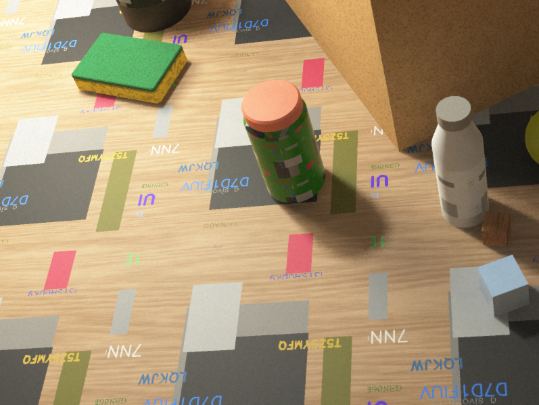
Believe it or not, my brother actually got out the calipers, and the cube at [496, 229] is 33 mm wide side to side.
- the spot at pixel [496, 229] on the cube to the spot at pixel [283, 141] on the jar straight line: 279 mm
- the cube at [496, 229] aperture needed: 33 mm
